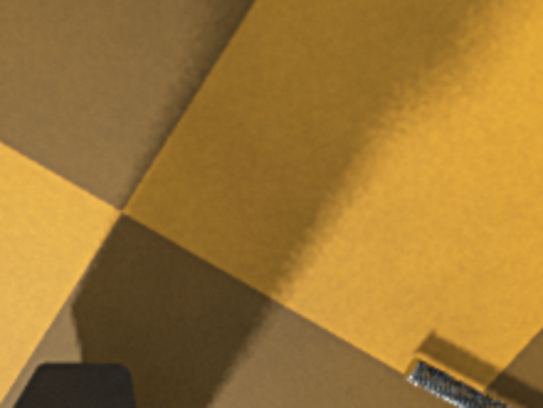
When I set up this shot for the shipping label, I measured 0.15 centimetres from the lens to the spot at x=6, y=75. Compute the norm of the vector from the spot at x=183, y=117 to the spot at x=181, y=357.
3 centimetres

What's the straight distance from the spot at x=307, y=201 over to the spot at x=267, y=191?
0.4 centimetres

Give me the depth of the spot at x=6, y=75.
I think there's been a mix-up: it looks like 10.3 centimetres, not 0.15 centimetres.

